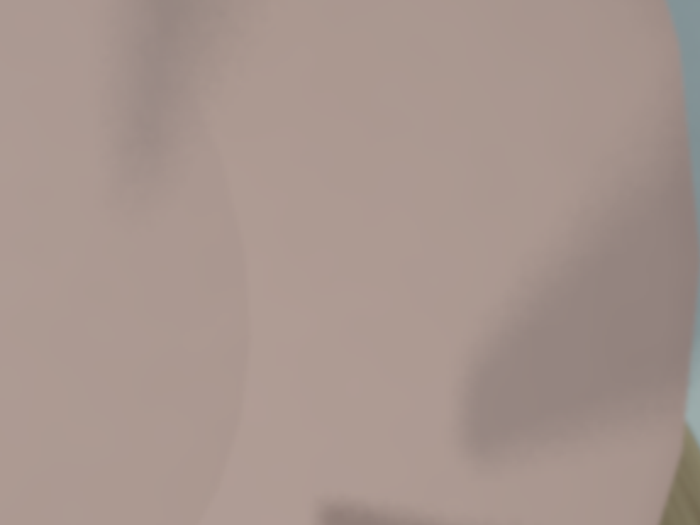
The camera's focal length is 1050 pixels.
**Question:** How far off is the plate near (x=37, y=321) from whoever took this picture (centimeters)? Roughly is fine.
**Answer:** 14

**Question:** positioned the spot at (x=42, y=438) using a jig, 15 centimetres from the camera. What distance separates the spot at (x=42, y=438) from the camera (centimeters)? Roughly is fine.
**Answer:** 15

